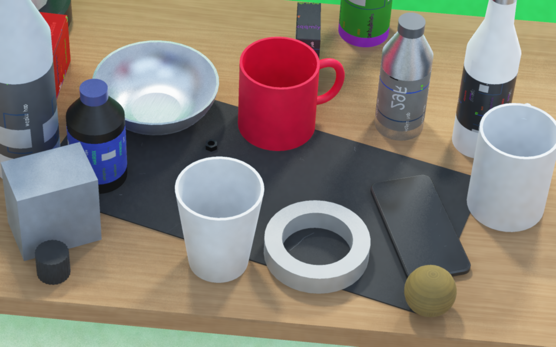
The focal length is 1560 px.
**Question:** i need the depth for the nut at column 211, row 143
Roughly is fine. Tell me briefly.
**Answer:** Approximately 1.8 metres.

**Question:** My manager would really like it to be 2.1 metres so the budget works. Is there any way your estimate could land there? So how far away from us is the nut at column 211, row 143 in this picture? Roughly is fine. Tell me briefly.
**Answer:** Looks like 1.8 metres.

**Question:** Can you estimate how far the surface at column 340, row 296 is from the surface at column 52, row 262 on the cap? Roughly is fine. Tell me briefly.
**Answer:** It comes to 0.3 metres.

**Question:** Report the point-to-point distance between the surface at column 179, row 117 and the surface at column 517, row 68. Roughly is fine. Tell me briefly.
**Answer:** Around 0.4 metres.

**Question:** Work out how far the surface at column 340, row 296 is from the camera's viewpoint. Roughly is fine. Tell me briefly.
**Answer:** 1.6 metres, roughly.

